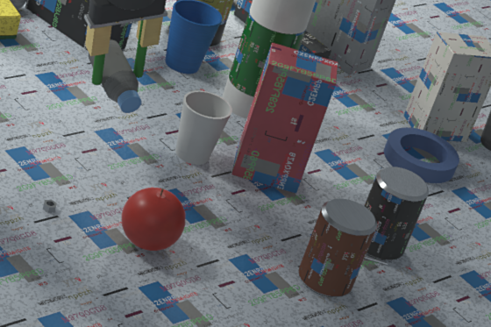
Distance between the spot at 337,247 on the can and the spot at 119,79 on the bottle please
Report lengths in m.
About 0.37 meters apart.
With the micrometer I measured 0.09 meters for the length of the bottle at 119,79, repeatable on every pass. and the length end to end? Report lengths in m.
0.09 meters.
